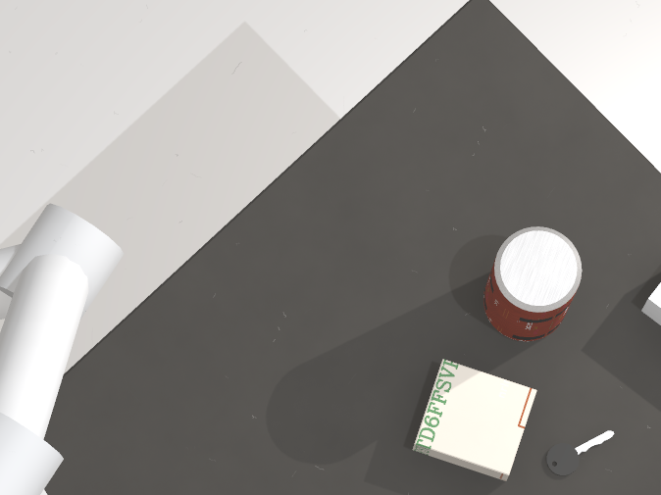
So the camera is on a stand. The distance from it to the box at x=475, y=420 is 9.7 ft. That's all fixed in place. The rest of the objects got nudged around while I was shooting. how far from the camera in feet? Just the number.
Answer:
9.7
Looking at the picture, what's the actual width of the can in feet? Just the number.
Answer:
0.2
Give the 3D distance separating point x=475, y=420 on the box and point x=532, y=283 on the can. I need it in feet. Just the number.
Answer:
0.4
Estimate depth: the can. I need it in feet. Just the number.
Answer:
9.5
